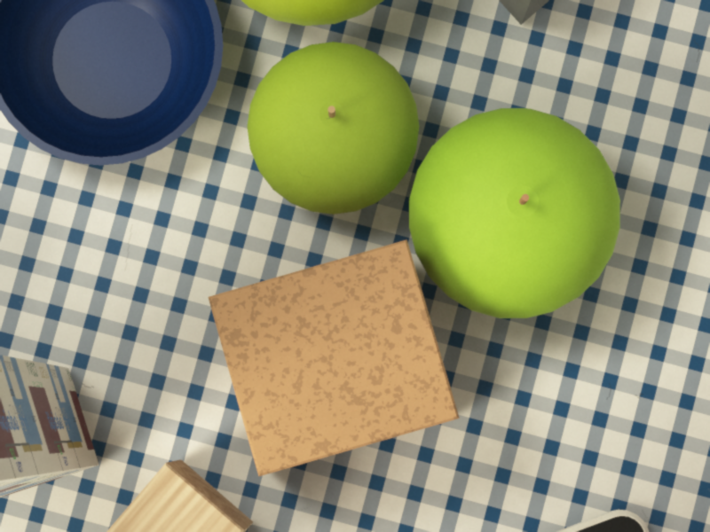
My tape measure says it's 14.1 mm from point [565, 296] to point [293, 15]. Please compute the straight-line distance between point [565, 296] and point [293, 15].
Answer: It looks closer to 14.1 cm, so I'd double-check that 14.1 mm.
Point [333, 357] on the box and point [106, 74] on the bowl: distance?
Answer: 15.5 cm.
